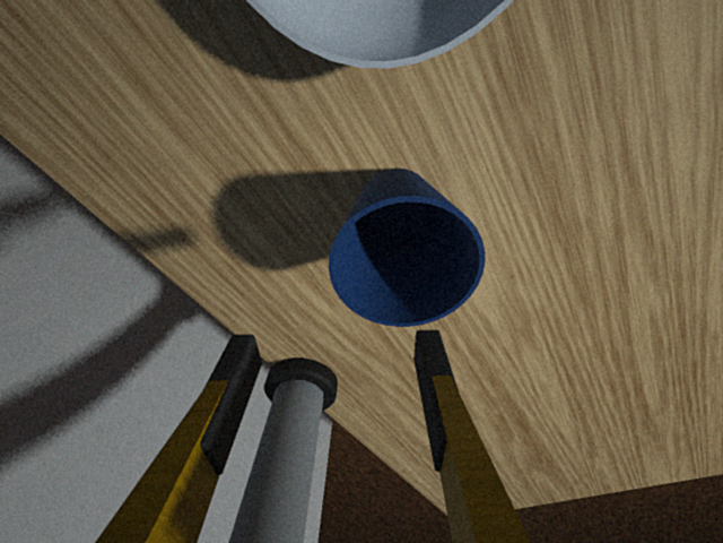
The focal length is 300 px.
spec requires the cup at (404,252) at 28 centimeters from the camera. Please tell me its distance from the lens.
roughly 24.5 centimeters

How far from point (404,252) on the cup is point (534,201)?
roughly 11.3 centimeters

